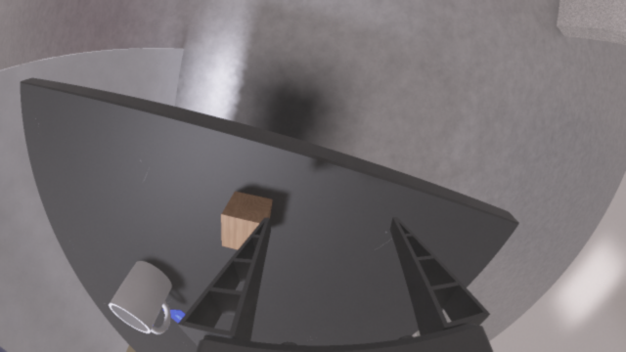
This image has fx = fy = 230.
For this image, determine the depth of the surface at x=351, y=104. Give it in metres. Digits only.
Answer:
1.008
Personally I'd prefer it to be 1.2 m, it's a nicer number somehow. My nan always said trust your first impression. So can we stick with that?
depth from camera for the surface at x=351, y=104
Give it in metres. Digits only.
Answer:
1.008
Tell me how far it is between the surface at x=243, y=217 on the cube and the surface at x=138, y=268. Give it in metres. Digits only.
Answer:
0.223
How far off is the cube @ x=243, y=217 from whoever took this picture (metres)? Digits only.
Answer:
0.166
